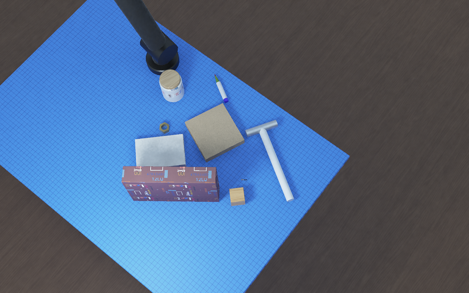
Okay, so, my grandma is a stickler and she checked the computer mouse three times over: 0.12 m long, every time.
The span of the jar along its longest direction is 0.1 m.
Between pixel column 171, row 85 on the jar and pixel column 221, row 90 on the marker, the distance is 0.2 m.
